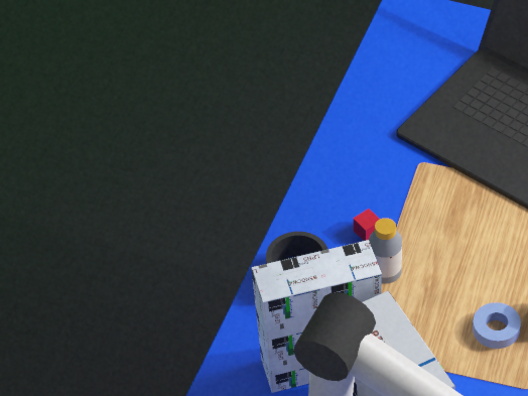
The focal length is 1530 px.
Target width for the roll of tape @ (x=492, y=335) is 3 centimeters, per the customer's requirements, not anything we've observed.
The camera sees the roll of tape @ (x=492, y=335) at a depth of 216 centimeters.
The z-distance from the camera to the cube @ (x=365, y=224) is 227 centimeters.
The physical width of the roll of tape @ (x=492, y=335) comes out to 7 centimeters.
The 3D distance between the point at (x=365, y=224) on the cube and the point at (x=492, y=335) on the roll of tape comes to 27 centimeters.
